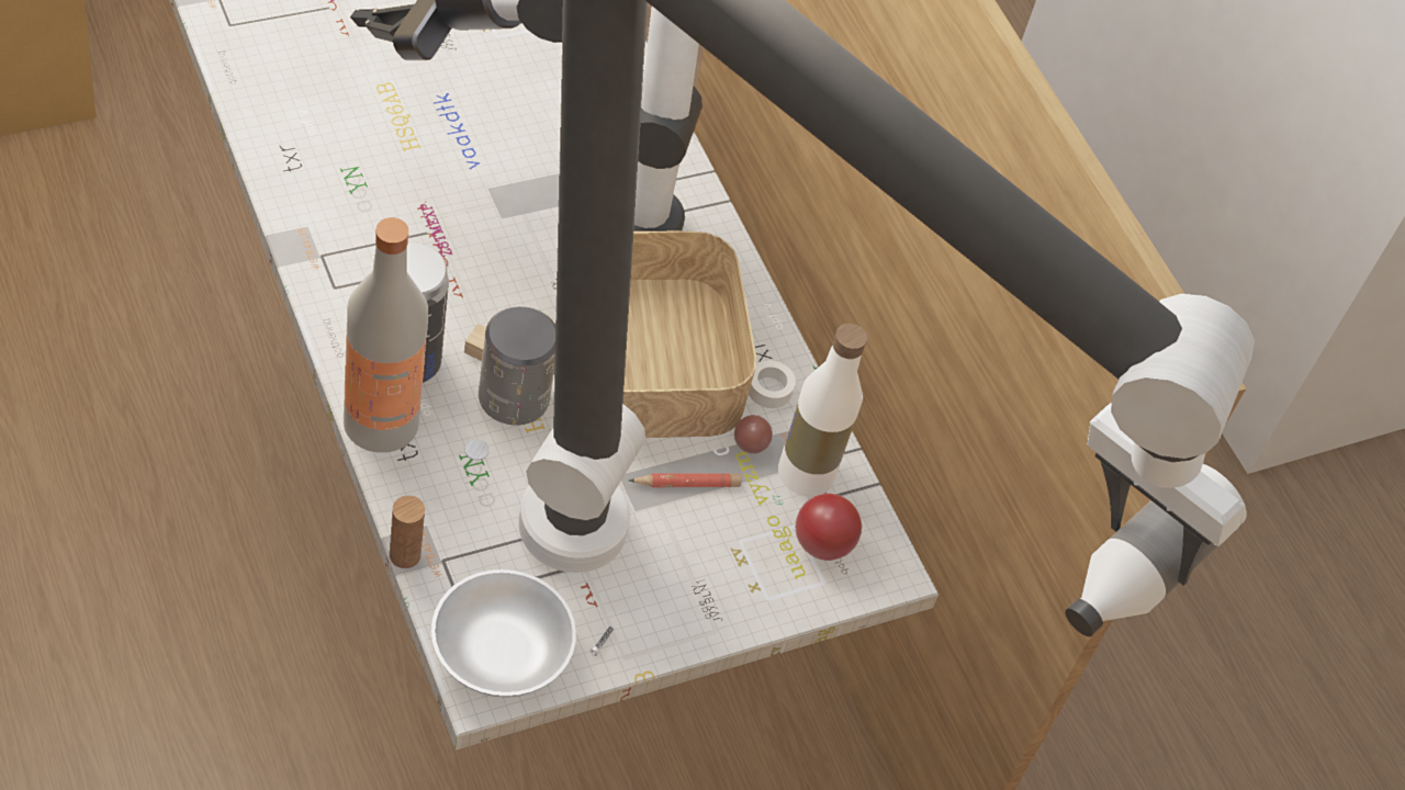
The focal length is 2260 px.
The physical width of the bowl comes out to 0.13 m.
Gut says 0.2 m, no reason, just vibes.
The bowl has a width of 0.13 m.
